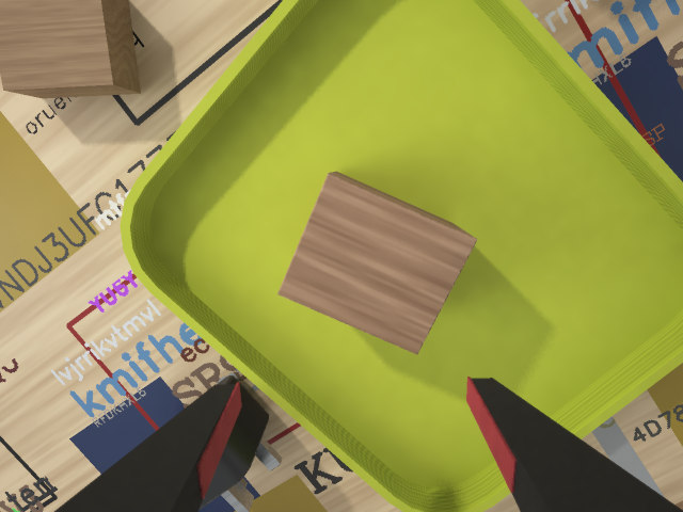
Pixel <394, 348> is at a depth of 18.3 cm.
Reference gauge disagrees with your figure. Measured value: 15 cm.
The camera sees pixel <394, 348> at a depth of 15 cm.
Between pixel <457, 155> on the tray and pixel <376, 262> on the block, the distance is 5.1 cm.
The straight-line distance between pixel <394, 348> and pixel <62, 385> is 13.2 cm.
